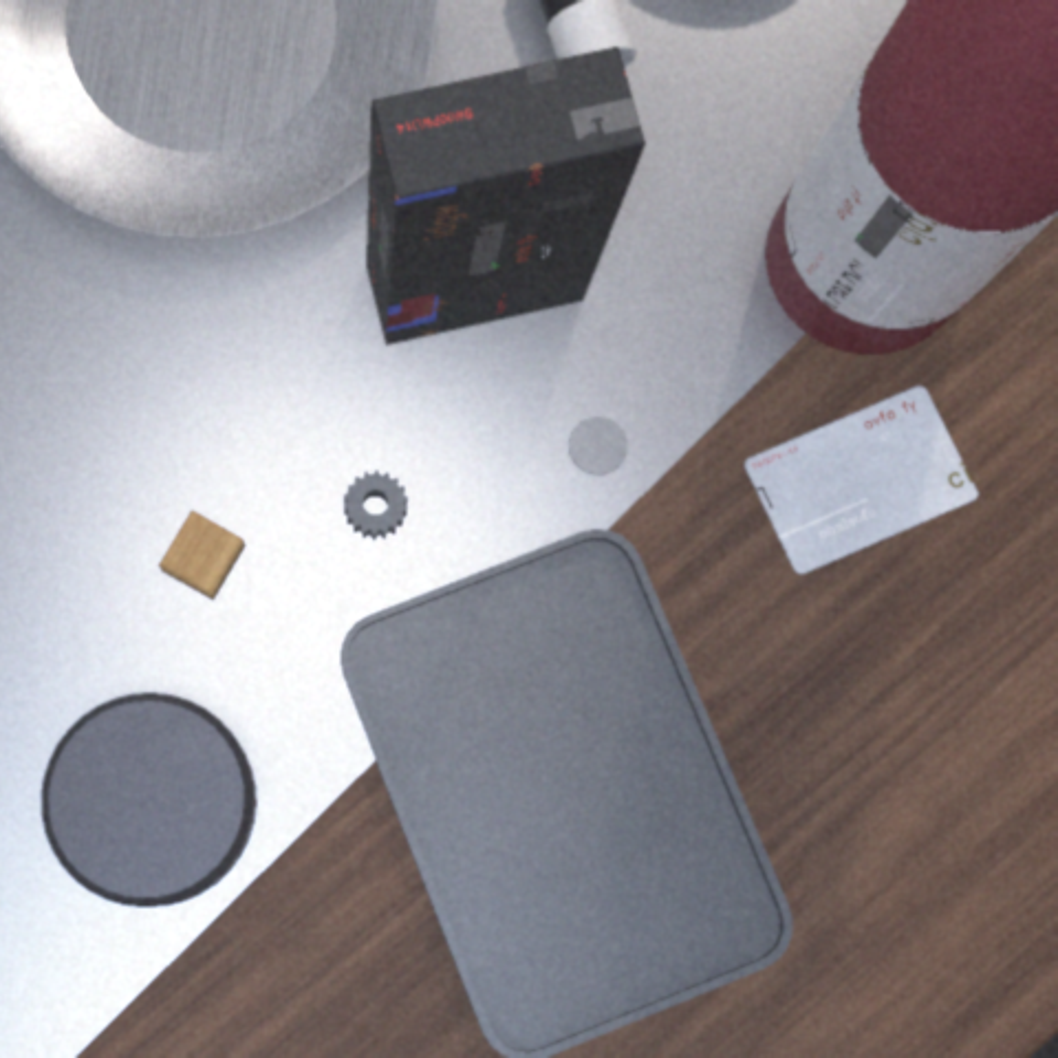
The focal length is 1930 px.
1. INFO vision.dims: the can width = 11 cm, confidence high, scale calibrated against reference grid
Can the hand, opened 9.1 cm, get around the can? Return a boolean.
False
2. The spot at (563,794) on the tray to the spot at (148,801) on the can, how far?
22 cm
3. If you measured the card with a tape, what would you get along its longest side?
11 cm
